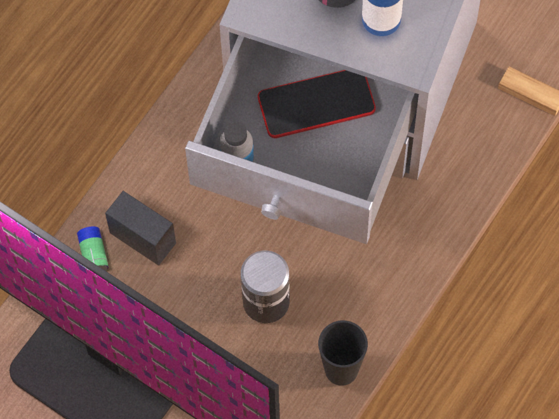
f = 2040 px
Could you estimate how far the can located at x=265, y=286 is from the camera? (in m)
Around 2.77m.
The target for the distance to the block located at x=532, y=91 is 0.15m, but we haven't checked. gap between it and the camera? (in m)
Around 2.99m.
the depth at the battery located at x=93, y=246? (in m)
Around 2.89m.
